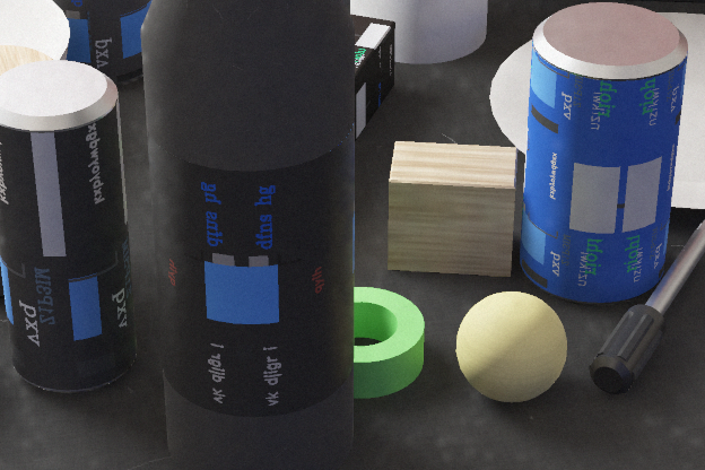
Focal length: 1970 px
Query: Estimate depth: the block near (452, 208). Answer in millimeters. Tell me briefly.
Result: Close to 882 mm.
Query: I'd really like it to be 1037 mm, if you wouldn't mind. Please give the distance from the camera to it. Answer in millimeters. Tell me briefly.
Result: That's 882 mm.
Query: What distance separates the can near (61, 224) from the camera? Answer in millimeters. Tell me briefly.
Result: That's 777 mm.
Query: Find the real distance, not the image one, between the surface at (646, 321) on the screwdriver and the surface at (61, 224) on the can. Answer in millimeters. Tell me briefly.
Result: Around 251 mm.
